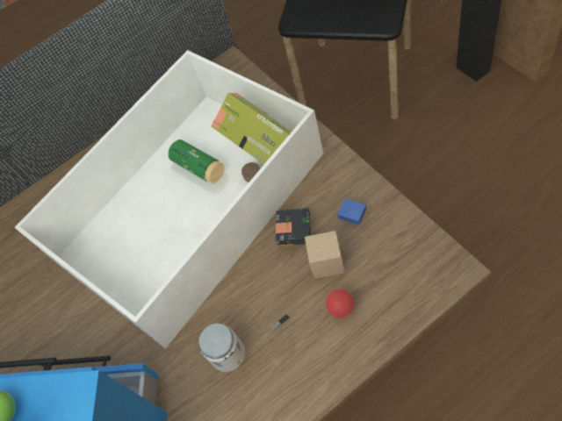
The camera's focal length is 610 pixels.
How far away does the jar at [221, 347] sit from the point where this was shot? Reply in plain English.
It's 1.198 m away.

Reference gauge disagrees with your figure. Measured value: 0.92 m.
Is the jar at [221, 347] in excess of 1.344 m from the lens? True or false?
false

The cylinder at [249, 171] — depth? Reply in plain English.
That's 1.147 m.

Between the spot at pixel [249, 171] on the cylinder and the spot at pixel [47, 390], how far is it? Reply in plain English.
0.545 m

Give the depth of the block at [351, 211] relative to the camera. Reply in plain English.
That's 1.064 m.

